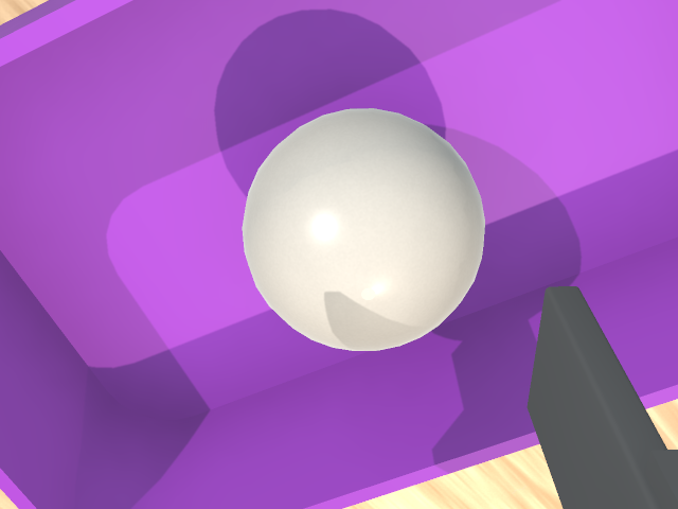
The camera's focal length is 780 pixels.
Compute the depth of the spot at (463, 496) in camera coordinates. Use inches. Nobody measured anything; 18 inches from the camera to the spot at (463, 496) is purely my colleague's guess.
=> 12.6 inches
